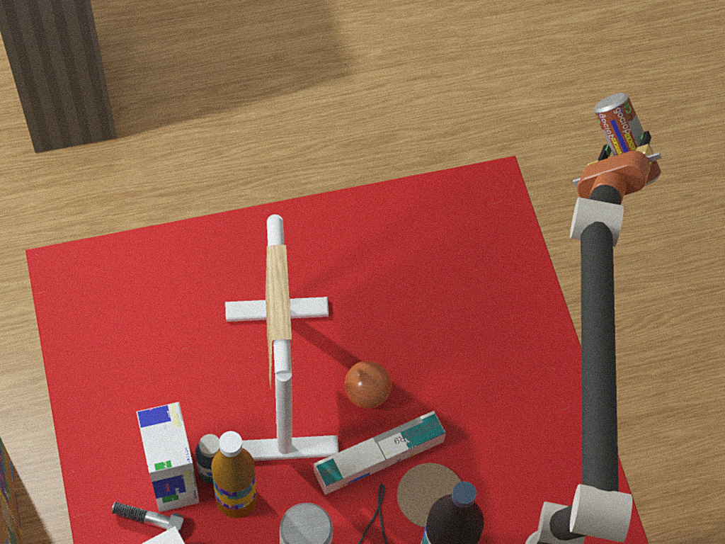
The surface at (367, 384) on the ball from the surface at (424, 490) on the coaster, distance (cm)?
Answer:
The vector from the surface at (367, 384) on the ball to the surface at (424, 490) on the coaster has a length of 18 centimetres.
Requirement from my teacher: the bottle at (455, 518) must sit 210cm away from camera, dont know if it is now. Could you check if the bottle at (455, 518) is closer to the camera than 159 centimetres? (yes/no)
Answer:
no
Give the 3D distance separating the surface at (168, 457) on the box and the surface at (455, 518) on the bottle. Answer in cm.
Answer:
The straight-line distance between the surface at (168, 457) on the box and the surface at (455, 518) on the bottle is 41 centimetres.
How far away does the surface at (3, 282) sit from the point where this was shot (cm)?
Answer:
The surface at (3, 282) is at a depth of 332 centimetres.
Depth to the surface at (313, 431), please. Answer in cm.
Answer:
The depth at the surface at (313, 431) is 226 centimetres.
